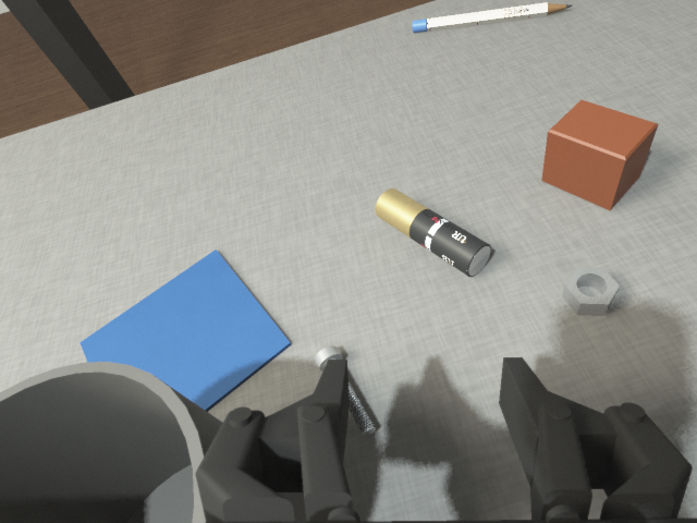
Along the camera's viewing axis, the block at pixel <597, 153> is 0.204m out.
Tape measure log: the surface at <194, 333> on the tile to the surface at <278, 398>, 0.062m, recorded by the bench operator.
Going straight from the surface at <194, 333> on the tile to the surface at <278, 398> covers 0.062m.
